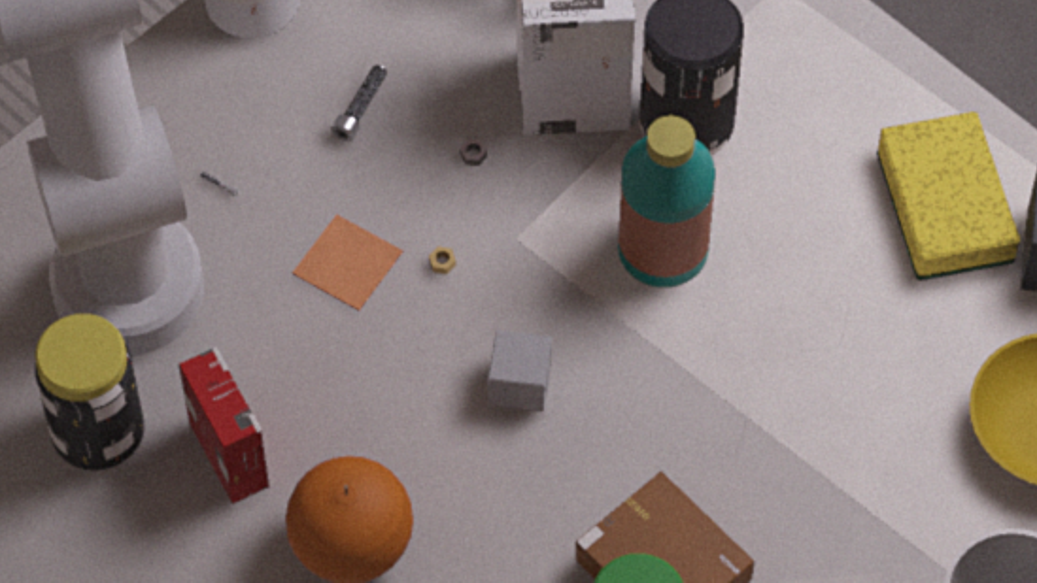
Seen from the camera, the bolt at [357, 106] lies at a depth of 2.32 m.
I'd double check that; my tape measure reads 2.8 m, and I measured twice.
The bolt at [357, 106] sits 2.8 m from the camera.
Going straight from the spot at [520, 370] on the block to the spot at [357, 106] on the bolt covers 0.3 m.
